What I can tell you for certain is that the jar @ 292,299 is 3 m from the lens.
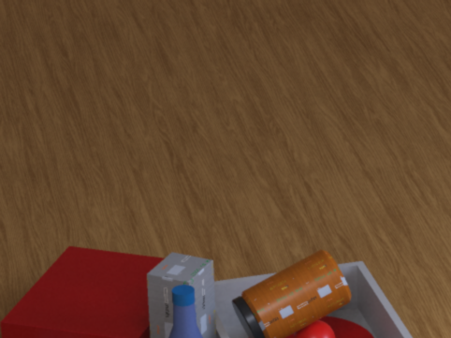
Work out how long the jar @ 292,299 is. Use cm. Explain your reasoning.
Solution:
Distance ≈ 300.0 cm (as stated)
Edge pixels: (242, 326), (341, 272)
Size in the image = √((341 - 242)² + (326 - 272)²) = 113 px
Focal length ≈ 2340 px
Actual size = distance · size in the image / focal length = 300.0 · 113 / 2340 = 14.5 cm
